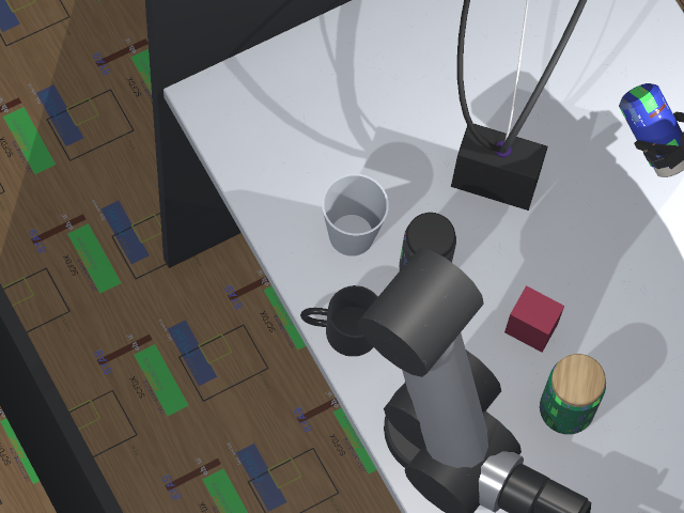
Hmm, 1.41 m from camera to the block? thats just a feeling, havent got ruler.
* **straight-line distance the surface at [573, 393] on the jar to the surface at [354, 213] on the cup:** 0.44 m.
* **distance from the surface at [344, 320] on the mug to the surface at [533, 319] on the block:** 0.27 m.
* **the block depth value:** 3.46 m.
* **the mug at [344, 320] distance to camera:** 3.52 m.
